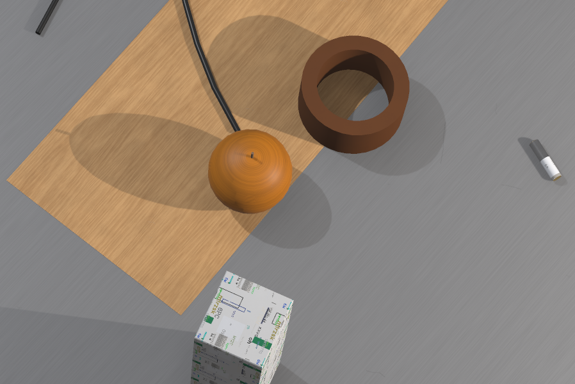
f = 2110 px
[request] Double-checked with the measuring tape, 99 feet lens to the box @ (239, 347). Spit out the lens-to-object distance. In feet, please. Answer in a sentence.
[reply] About 5.9 feet, going by the photo. Is 99 feet a typo?
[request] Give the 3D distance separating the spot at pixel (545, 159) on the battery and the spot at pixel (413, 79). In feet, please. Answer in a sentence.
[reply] I'd say 0.5 feet.
